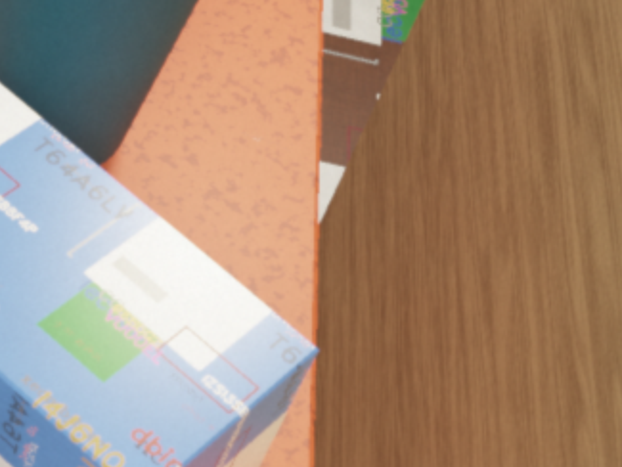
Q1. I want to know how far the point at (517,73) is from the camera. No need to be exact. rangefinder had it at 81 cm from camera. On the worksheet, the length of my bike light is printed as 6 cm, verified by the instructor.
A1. 81 cm

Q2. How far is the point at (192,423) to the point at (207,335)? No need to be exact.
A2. Approximately 3 cm

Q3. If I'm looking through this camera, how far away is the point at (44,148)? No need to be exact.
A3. Approximately 48 cm

